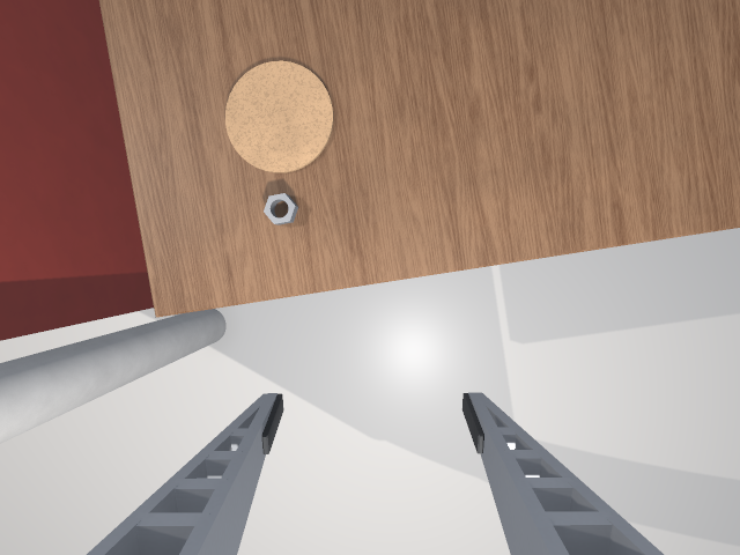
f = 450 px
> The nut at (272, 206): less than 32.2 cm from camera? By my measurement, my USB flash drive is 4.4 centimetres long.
No.
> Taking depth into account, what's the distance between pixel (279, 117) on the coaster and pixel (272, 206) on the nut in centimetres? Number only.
8.2
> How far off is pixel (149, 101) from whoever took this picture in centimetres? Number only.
41.9
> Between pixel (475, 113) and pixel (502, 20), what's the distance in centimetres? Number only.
8.4
